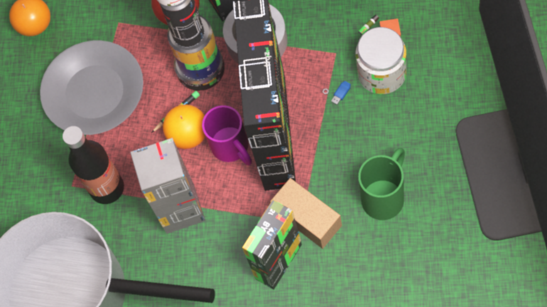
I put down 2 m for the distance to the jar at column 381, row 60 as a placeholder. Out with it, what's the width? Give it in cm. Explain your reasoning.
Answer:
Depth ≈ 206.6 cm
Edges: (356, 60), (406, 60)
Span in the image = 406 - 356 = 50 px
Focal length ≈ 1250 px
Actual span = depth · span in the image / focal length = 206.6 · 50 / 1250 = 8.3 cm
